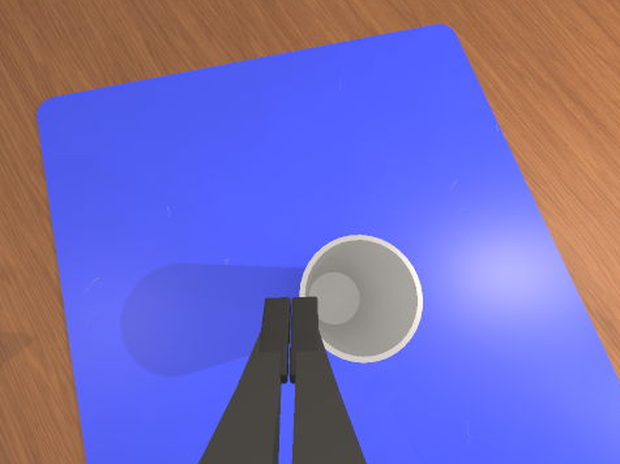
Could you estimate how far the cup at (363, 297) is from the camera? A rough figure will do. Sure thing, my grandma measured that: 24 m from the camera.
I think there's been a mix-up: it looks like 24 cm, not 24 m.
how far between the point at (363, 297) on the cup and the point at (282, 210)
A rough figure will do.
Around 10 cm
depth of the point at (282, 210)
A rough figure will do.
Around 26 cm
